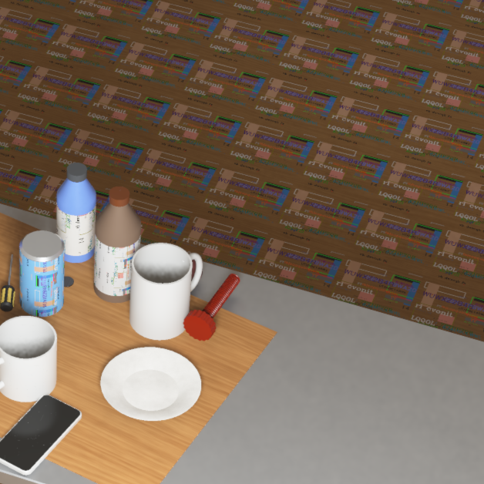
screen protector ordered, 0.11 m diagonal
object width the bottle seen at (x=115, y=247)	0.07 m
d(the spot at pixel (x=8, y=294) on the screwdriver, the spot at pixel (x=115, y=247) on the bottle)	0.18 m
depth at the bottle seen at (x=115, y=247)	3.2 m
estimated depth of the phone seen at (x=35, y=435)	3.08 m
